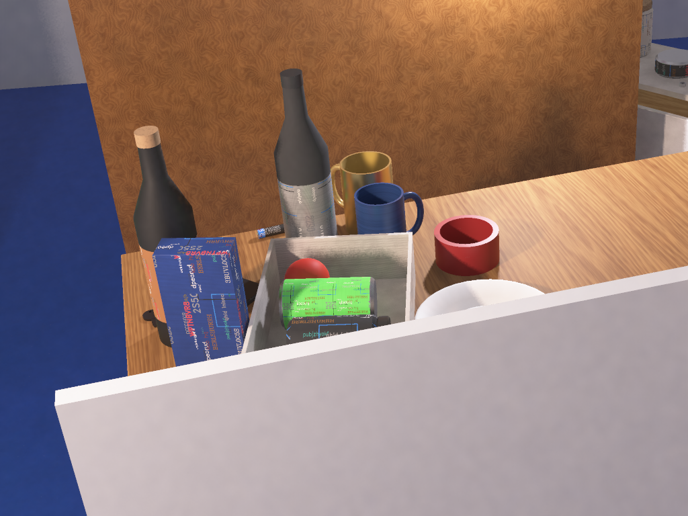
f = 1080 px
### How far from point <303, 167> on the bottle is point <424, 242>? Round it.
0.25 meters

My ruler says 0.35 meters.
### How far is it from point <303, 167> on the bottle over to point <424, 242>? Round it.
0.35 meters

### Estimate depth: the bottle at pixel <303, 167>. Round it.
2.05 meters

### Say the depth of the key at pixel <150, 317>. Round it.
2.1 meters

